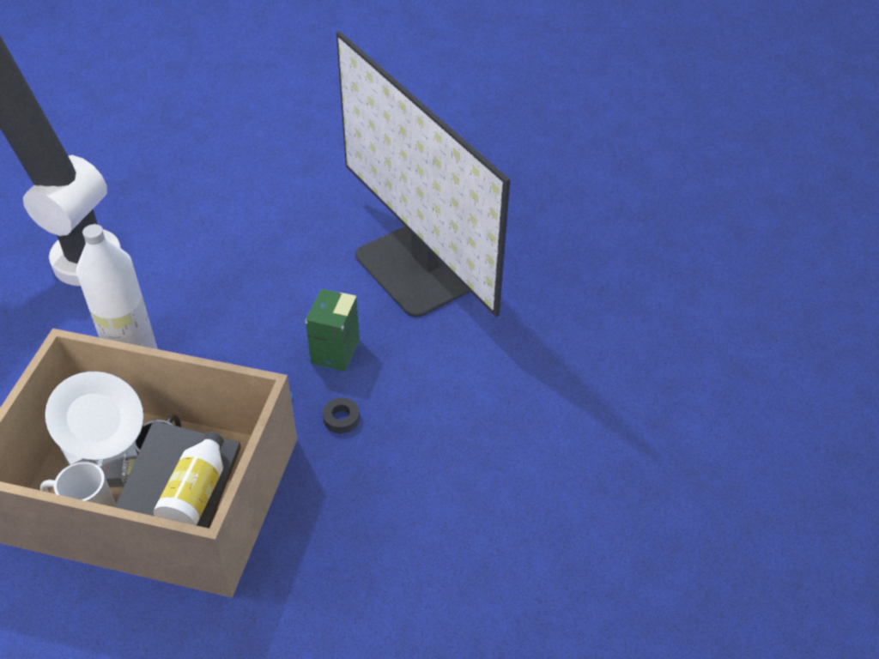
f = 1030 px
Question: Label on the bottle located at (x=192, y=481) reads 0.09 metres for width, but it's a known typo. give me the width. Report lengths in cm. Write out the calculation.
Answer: Depth: about 149.4 cm
Edges: (175, 469), (213, 488)
Apparent span = sqrt((213 - 175)^2 + (488 - 469)^2) = 42 px
True span = depth * apparent span / focal length = 149.4 * 42 / 1030 = 6.1 cm
